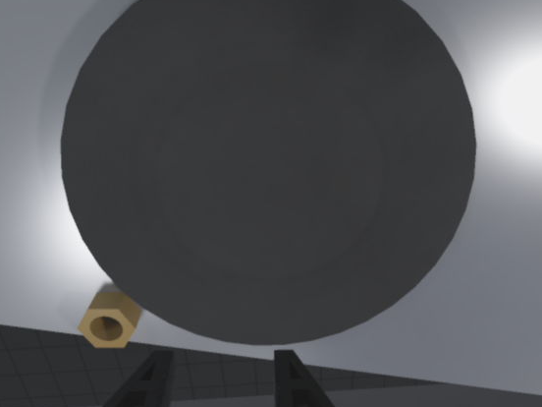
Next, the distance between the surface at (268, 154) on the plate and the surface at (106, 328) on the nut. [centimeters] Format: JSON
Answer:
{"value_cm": 16.2}
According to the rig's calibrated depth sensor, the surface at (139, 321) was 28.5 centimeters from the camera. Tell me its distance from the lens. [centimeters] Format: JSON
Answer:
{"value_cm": 28.5}
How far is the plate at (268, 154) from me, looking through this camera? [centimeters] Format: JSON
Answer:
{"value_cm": 23.2}
